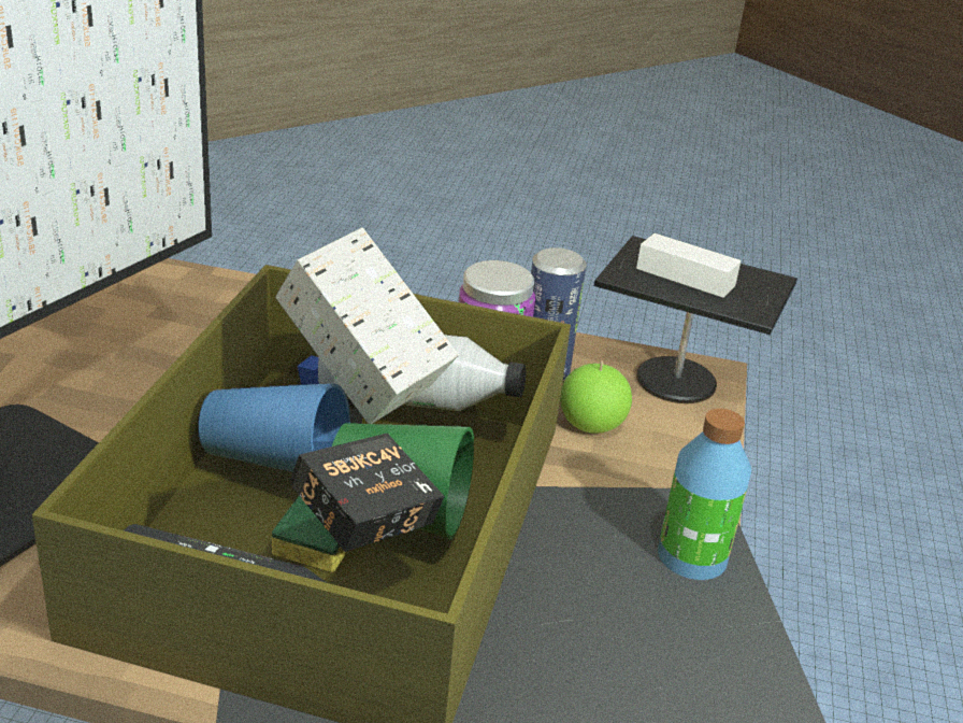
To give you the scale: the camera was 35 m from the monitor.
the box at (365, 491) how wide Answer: approximately 3.5 inches
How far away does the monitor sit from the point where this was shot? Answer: 35 m can't be right. It looks like about 35.4 inches.
